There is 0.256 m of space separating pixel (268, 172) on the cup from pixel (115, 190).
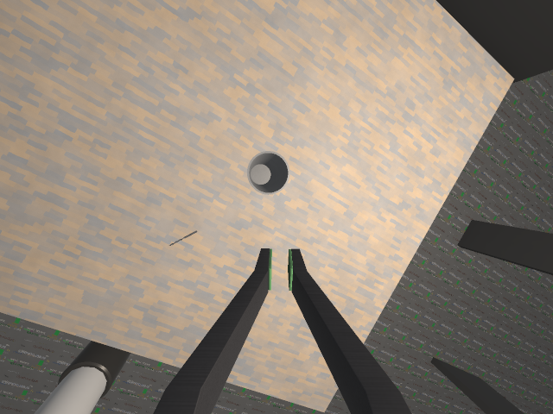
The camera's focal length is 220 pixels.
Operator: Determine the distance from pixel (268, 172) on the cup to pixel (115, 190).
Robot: 0.256 m.
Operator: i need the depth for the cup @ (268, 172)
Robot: About 0.396 m.
